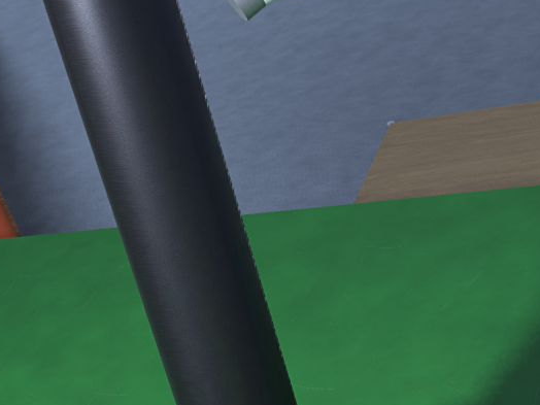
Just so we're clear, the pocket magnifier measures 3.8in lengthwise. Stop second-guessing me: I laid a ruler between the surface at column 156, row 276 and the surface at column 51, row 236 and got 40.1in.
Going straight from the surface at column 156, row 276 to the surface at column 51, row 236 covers 40.1in.
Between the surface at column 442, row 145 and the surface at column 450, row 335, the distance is 50.3in.
